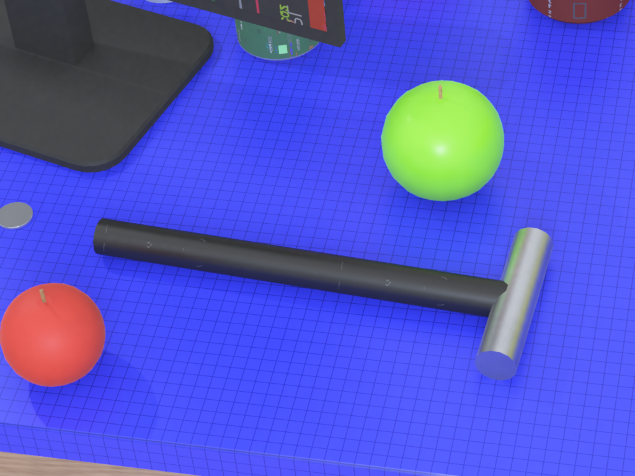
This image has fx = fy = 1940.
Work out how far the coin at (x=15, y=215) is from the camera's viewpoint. 1344 mm.
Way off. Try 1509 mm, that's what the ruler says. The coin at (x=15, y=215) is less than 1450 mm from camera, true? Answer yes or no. No.
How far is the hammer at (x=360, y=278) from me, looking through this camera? 1400 mm.
